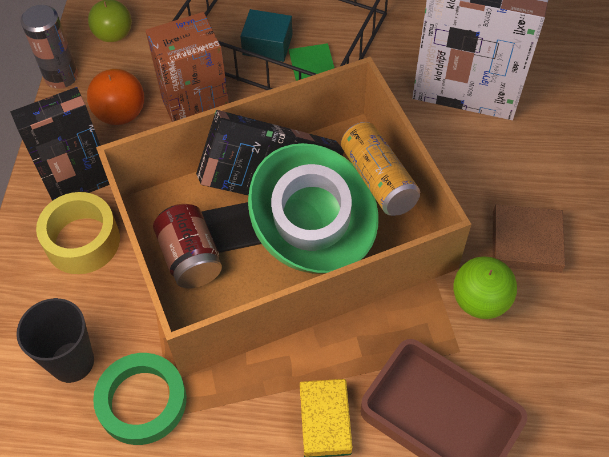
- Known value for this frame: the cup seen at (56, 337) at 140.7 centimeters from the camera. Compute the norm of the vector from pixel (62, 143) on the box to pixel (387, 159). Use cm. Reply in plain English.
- Pixel (62, 143) on the box and pixel (387, 159) are 53.7 centimeters apart.
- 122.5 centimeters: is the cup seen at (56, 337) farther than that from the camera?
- yep
